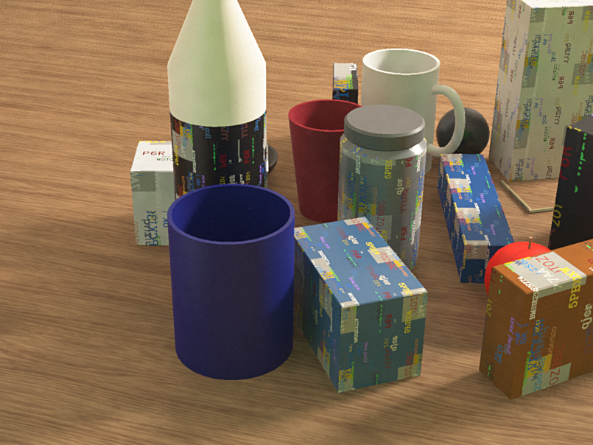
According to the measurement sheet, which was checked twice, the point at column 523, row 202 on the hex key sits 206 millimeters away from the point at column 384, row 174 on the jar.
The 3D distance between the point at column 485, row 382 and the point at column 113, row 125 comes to 516 millimeters.
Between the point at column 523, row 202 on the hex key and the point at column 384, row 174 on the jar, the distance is 206 millimeters.
